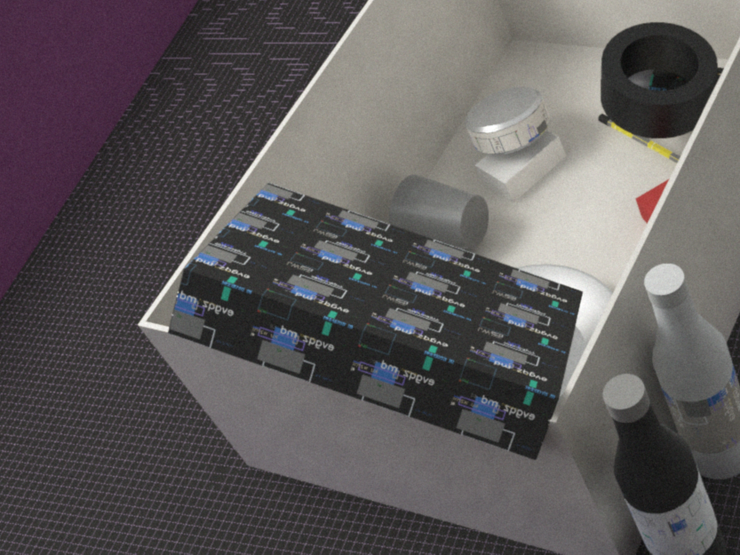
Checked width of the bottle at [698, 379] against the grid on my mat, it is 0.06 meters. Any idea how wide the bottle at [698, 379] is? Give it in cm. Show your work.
Actual size ≈ 6.0 cm (from the question)
So the width is 6.0 cm.
